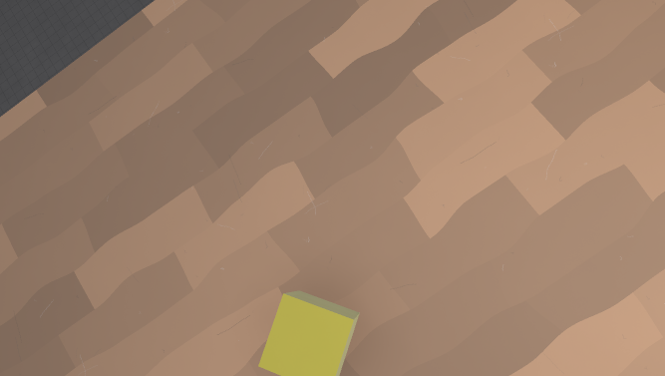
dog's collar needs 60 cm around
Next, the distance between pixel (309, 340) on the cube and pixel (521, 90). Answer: 19.3 cm.
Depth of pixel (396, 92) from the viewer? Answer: 27.3 cm.
